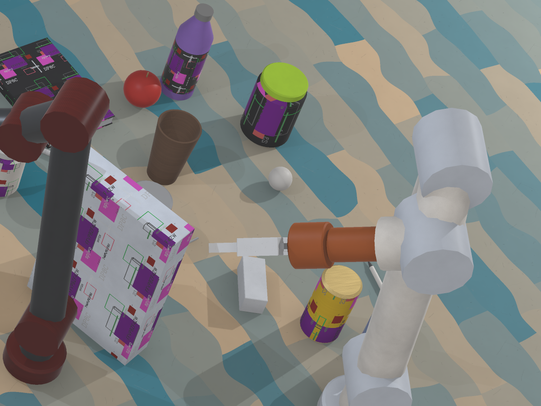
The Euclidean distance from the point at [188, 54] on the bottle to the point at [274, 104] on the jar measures 0.17 m.
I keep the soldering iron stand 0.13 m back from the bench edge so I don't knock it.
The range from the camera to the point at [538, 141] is 3.85 m.
